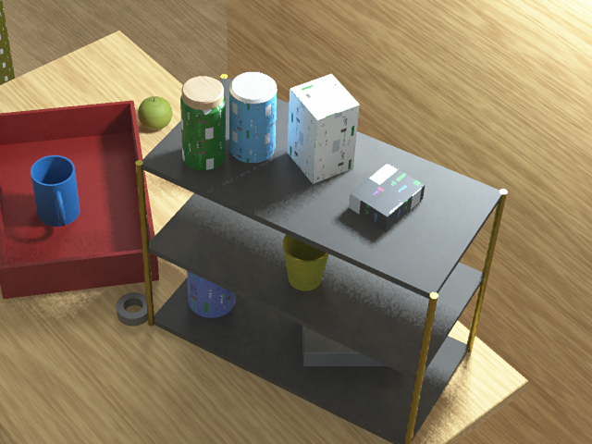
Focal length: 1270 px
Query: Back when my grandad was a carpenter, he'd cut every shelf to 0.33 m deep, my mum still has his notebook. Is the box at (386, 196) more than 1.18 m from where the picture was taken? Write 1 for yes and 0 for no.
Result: 1
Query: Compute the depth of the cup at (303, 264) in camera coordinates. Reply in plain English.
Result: Somewhere near 1.84 m.
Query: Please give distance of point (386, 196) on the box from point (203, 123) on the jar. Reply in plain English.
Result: They're about 0.27 m apart.
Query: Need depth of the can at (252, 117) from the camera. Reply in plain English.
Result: That's 1.75 m.
